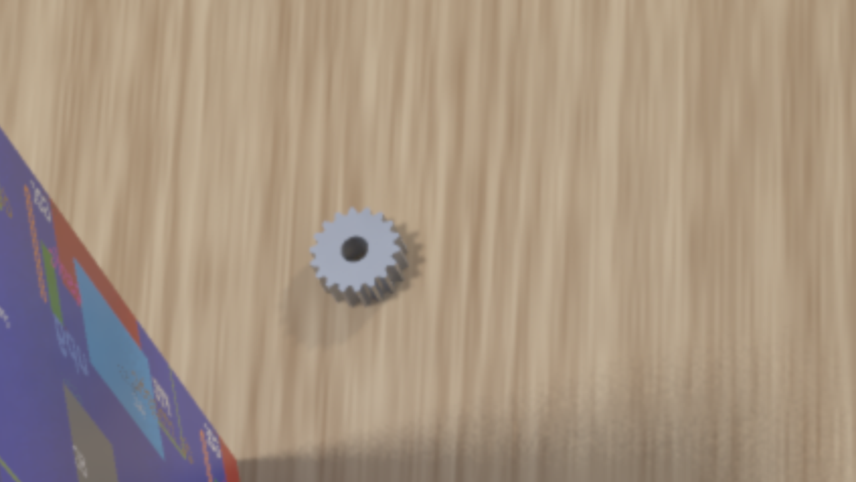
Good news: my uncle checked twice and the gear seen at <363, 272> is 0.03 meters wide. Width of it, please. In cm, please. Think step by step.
Real size ≈ 3.0 cm (your figure)
Answer: 3.0 cm
